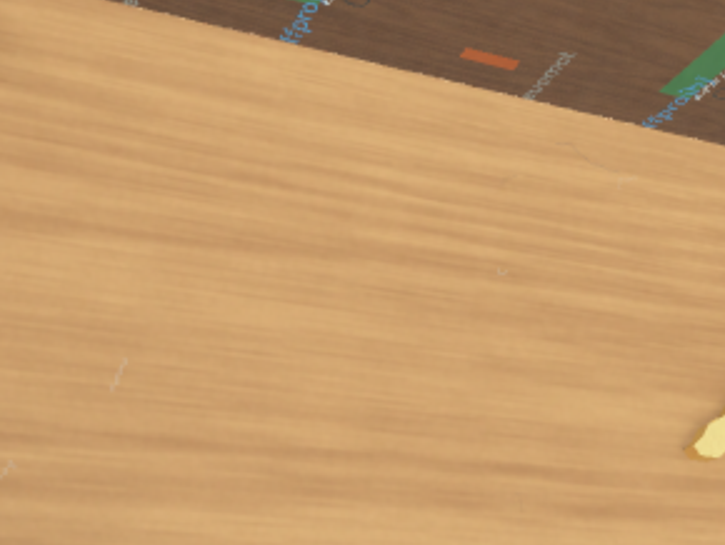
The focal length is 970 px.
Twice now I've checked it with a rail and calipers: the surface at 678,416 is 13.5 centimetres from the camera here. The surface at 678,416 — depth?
13.5 centimetres
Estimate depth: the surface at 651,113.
62.6 centimetres
